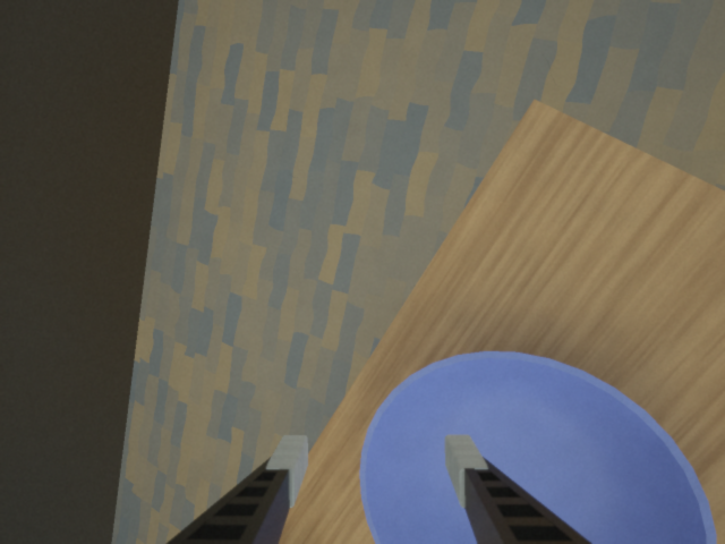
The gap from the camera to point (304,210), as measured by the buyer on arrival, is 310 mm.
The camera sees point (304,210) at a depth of 310 mm.
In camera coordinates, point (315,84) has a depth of 298 mm.
